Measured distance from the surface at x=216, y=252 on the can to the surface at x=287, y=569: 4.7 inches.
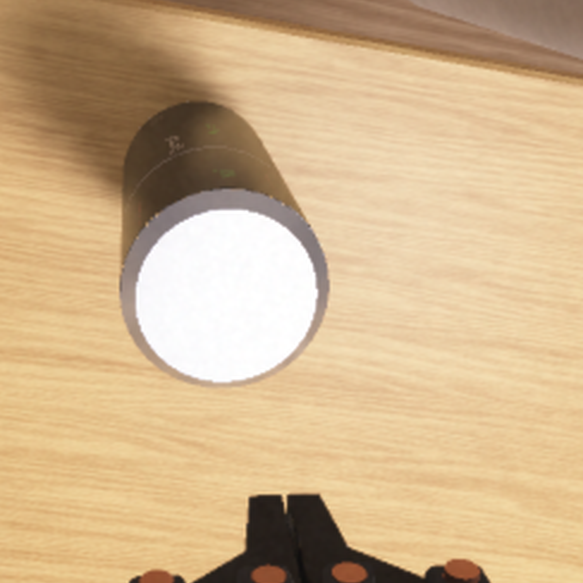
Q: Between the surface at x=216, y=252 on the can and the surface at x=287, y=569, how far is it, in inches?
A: 4.7 inches.
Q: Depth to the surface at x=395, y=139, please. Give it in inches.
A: Roughly 15 inches.
